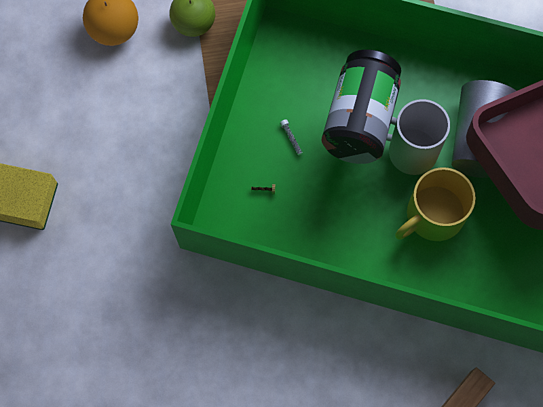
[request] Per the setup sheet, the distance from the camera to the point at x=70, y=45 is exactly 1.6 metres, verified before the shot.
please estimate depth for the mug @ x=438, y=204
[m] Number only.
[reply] 1.5
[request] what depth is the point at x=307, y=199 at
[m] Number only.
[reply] 1.51
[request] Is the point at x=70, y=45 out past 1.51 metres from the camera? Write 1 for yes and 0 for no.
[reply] 1
